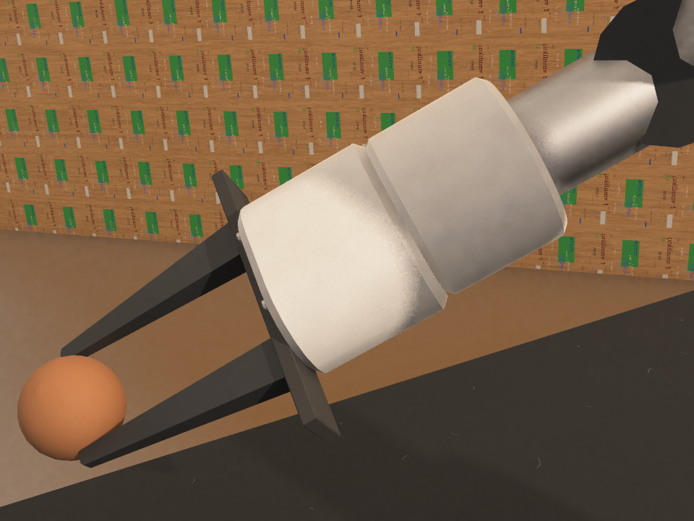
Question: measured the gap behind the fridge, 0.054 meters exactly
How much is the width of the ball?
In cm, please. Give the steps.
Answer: Distance from the camera ≈ 33.5 cm
Edges: (27, 439), (111, 371)
Span in pixels = √((111 - 27)² + (439 - 371)²) = 108 px
Focal length ≈ 830 px
Physical span = distance from the camera × span in pixels / focal length = 33.5 × 108 / 830 = 4.4 cm
